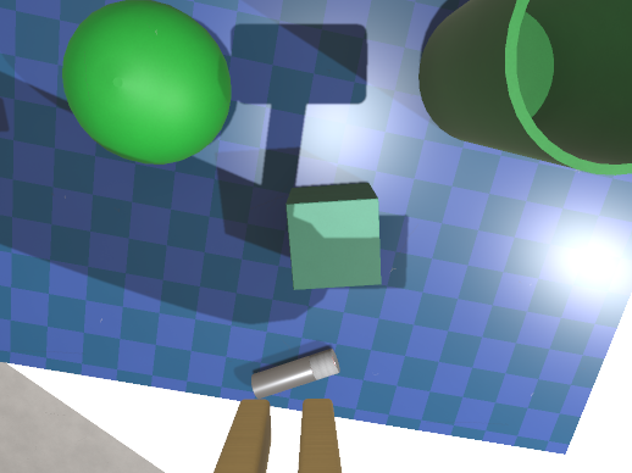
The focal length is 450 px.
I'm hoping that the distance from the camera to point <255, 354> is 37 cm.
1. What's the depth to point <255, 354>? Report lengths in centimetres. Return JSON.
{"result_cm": 26.6}
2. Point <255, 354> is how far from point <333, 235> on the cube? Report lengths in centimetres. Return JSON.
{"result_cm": 10.5}
